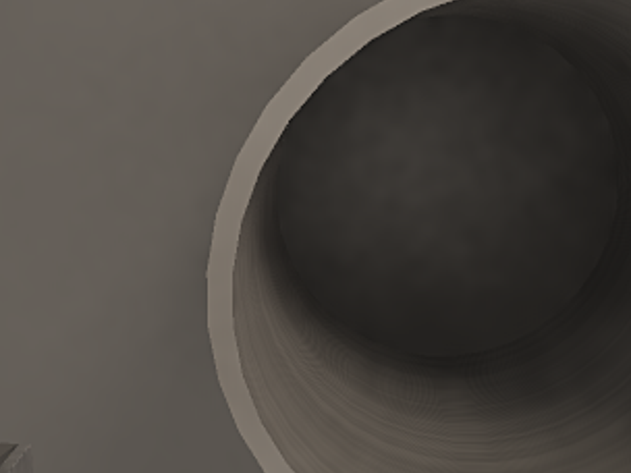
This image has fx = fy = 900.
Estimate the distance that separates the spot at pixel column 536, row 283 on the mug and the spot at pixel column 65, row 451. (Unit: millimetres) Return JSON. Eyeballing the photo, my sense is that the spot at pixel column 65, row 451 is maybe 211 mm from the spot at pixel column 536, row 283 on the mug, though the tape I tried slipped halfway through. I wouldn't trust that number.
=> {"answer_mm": 115}
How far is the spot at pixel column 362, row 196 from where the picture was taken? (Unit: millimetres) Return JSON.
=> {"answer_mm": 193}
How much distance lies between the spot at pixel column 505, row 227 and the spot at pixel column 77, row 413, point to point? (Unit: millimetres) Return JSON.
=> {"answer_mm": 106}
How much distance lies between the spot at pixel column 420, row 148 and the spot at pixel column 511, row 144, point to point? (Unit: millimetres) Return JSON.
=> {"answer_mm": 19}
